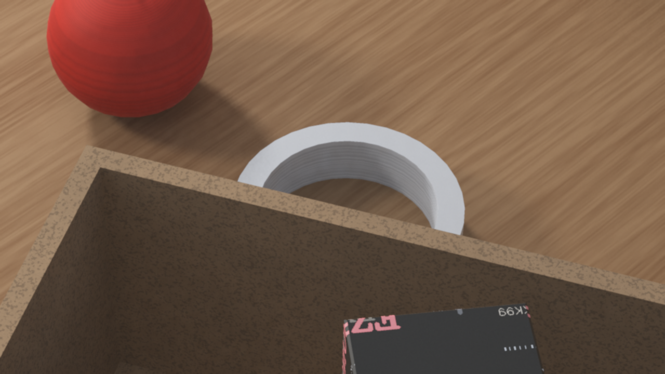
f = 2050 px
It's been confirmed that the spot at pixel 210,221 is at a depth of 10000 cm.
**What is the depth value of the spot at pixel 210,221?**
It looks closer to 75 cm, so I'd double-check that 10000 cm.

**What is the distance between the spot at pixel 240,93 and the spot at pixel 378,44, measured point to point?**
That's roughly 7.2 cm.

